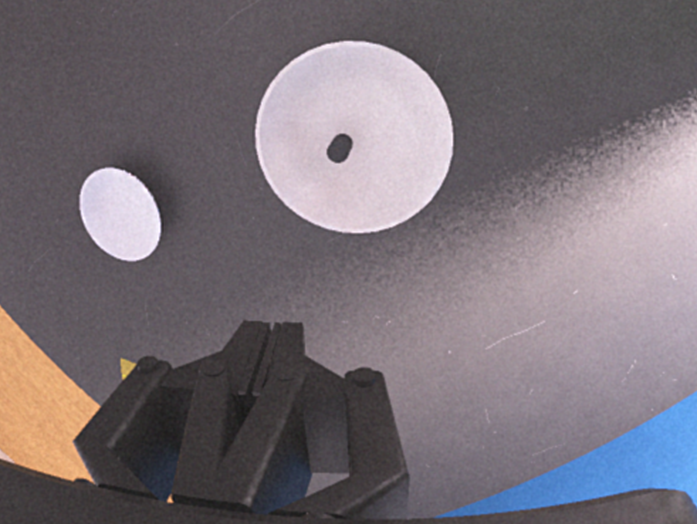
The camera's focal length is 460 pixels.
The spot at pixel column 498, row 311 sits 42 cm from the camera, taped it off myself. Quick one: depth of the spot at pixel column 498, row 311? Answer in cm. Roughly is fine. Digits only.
42

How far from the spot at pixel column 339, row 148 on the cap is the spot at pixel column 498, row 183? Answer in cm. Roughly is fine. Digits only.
13

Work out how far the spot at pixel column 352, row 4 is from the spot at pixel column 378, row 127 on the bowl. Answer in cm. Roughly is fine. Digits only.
10

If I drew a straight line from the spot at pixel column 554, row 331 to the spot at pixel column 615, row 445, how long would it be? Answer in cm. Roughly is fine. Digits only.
22

